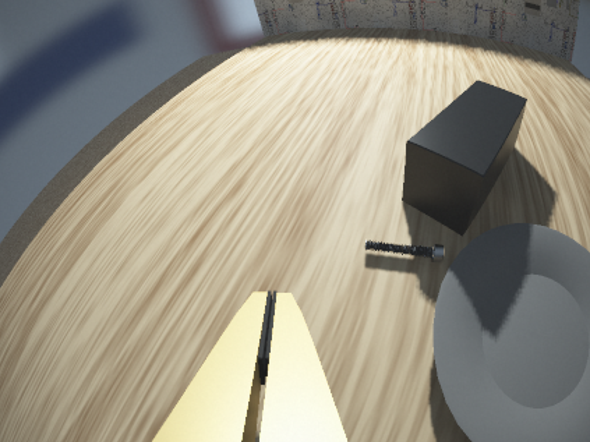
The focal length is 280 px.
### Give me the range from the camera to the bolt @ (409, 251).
177 millimetres

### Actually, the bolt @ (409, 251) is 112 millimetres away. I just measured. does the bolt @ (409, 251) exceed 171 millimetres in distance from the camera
Nope

